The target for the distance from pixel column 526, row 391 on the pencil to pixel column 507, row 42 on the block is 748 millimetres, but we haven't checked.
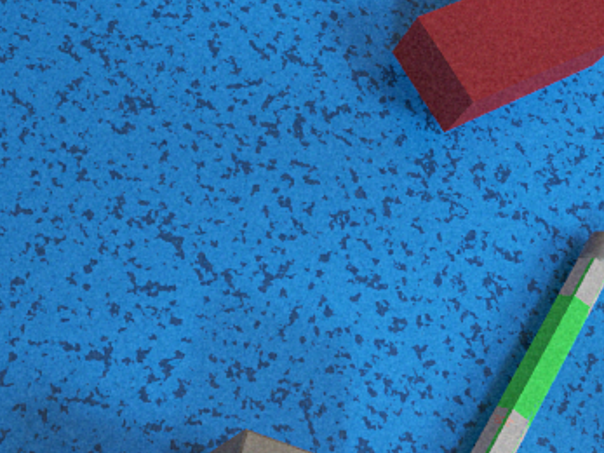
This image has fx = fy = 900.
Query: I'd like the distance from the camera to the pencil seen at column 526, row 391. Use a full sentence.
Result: The range from the camera to the pencil seen at column 526, row 391 is 234 millimetres.
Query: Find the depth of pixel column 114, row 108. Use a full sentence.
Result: The camera is separated from pixel column 114, row 108 by 237 millimetres.
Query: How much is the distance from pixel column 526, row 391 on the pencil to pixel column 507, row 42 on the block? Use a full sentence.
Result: The segment joining pixel column 526, row 391 on the pencil and pixel column 507, row 42 on the block has a length of 100 millimetres.
